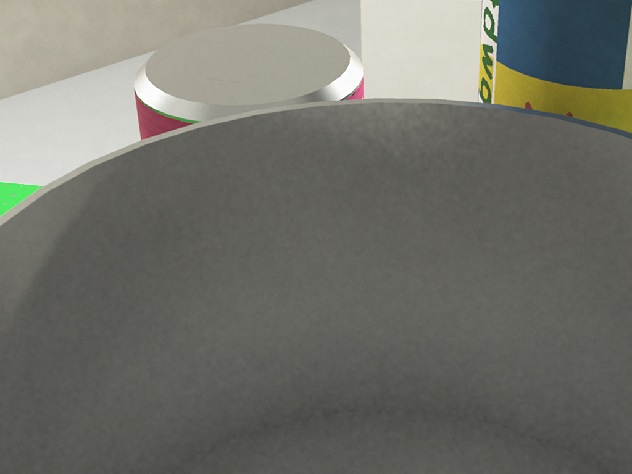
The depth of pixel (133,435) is 34 centimeters.
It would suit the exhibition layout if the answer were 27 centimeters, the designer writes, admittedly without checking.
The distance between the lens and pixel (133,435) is 34 centimeters.
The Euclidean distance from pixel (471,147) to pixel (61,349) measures 12.7 centimeters.
